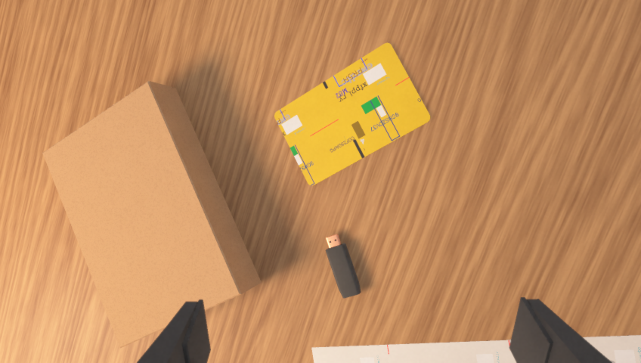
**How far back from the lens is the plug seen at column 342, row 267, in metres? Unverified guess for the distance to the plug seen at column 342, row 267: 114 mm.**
The depth is 0.272 m.

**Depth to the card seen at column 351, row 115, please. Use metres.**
Around 0.273 m.

